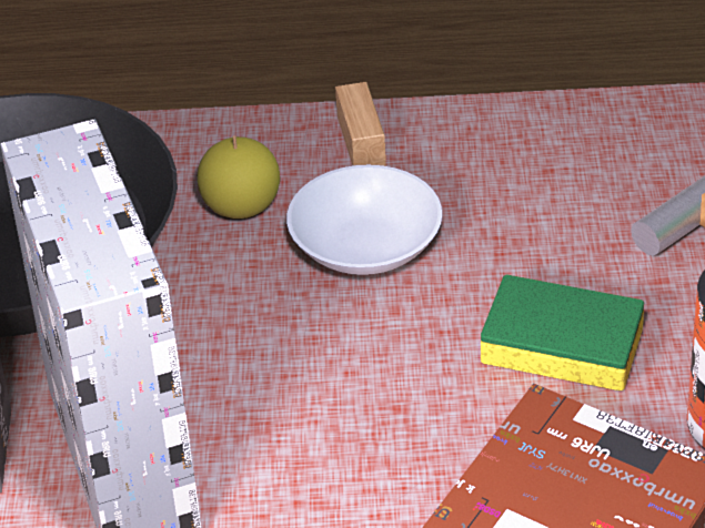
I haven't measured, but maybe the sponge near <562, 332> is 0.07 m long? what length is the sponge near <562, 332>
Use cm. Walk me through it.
Depth ≈ 130.1 cm
Opposite edges: (488, 316), (637, 346)
Span in pixels = √((637 - 488)² + (346 - 316)²) = 152 px
Focal length ≈ 1990 px
True span = depth × span in pixels / focal length = 130.1 × 152 / 1990 = 9.9 cm
